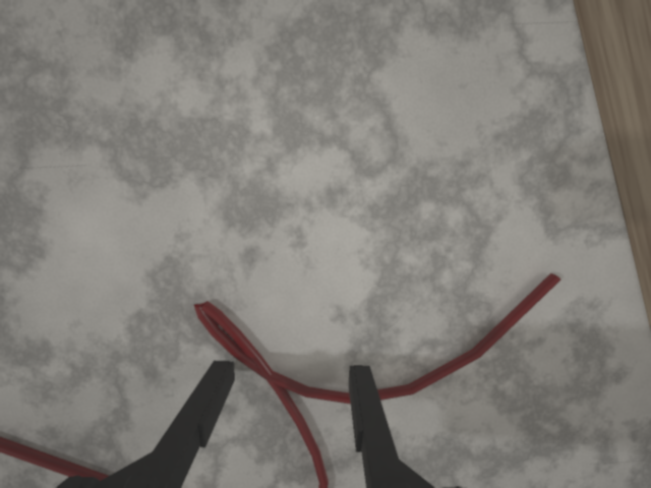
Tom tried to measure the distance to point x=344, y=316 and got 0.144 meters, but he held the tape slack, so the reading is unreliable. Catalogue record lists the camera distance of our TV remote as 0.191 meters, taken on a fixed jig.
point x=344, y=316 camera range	0.114 meters
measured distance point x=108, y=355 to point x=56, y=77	0.11 meters
